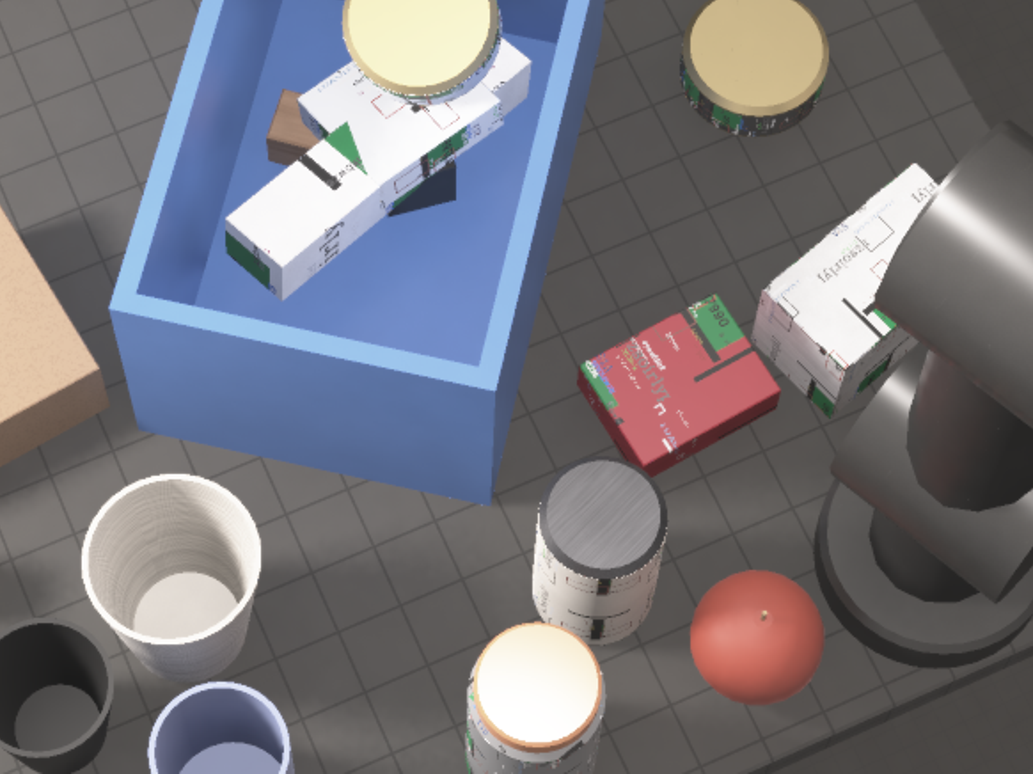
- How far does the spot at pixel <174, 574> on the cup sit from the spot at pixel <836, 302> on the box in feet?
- Somewhere around 1.3 feet.
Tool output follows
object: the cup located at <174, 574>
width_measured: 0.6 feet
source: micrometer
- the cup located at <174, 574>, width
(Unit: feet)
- 0.6 feet wide.
